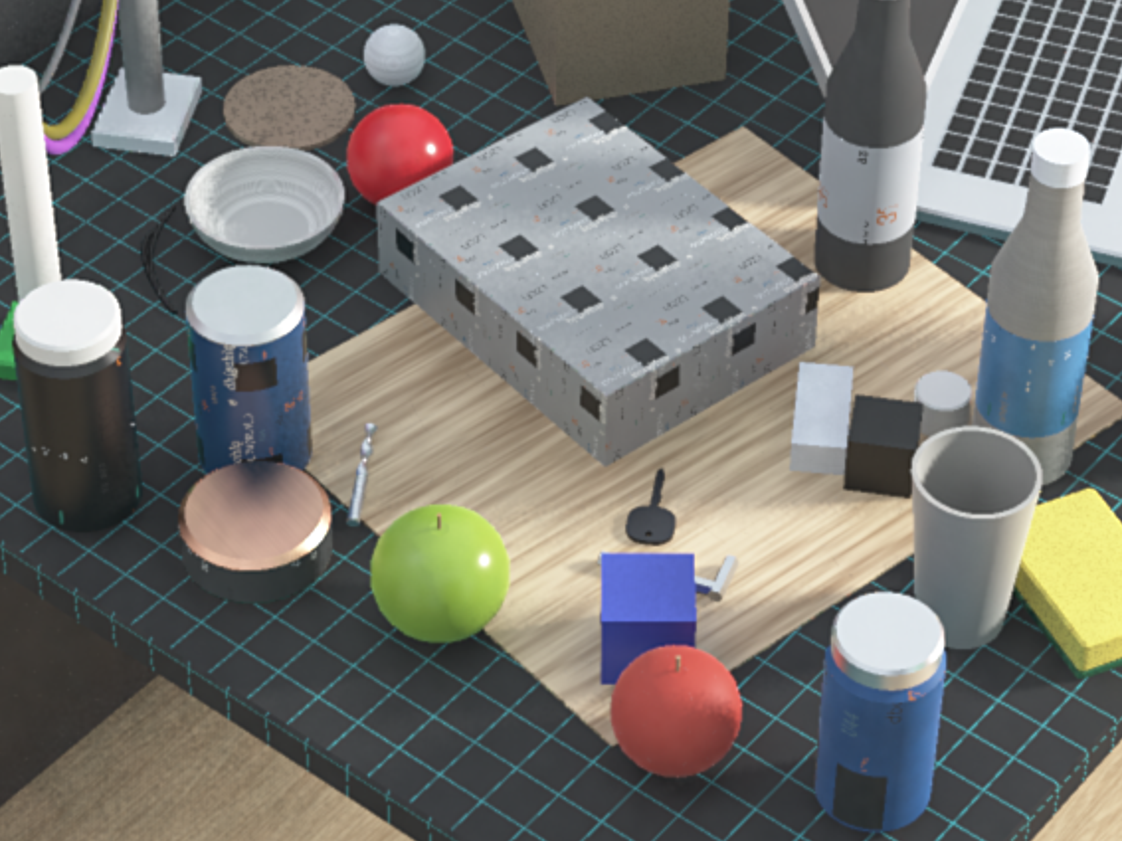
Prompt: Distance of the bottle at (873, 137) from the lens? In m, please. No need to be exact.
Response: 2 m

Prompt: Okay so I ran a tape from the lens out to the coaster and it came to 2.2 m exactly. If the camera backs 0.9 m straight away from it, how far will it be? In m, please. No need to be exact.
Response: 3.1 m

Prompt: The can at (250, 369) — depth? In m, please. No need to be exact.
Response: 1.9 m

